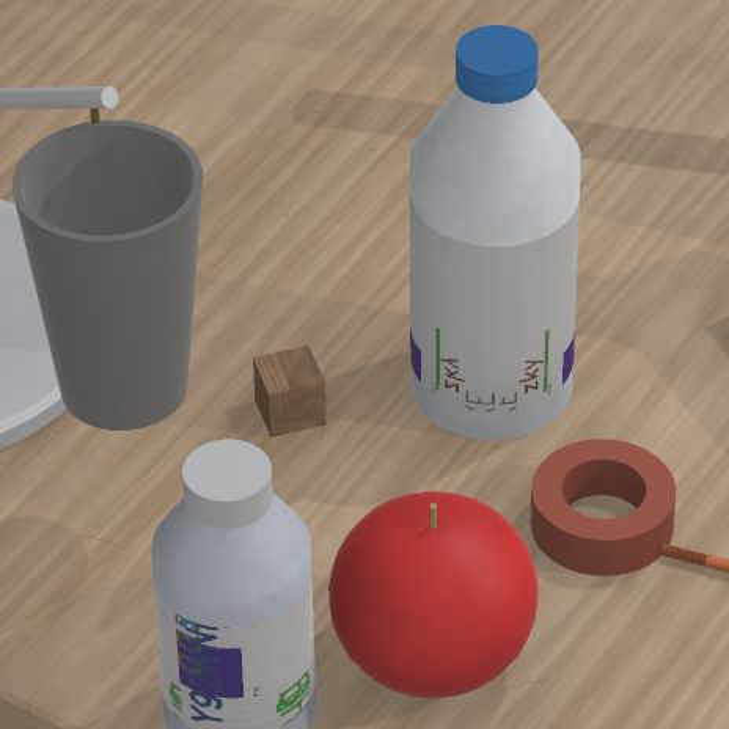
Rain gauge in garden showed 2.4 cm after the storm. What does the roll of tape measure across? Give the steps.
Distance from the camera: about 132.2 cm
Edges: (531, 507), (674, 507)
Span in pixels = 674 - 531 = 143 px
Focal length: about 3540 px
Real span = distance from the camera * span in pixels / focal length = 132.2 * 143 / 3540 = 5.3 cm
